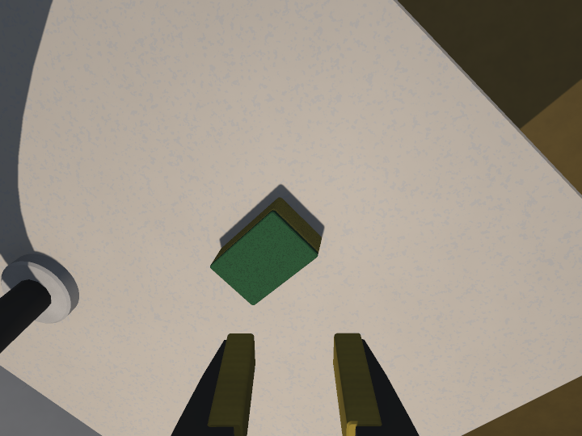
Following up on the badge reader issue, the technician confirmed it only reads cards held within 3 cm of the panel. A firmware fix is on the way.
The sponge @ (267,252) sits 42 cm from the camera.
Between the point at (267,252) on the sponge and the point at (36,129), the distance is 27 cm.
